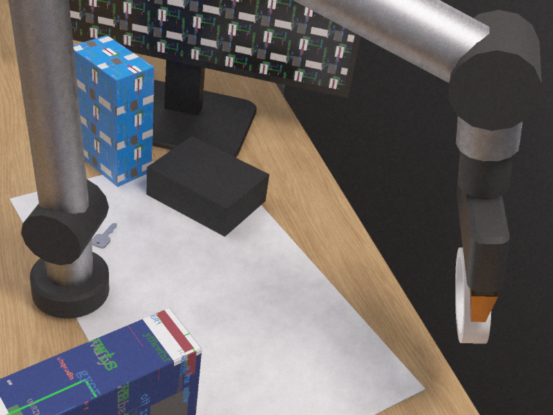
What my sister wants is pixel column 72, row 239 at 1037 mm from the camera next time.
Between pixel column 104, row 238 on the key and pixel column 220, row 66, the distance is 322 mm.
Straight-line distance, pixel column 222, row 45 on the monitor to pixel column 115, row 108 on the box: 210 mm.
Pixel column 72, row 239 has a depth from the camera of 798 mm.
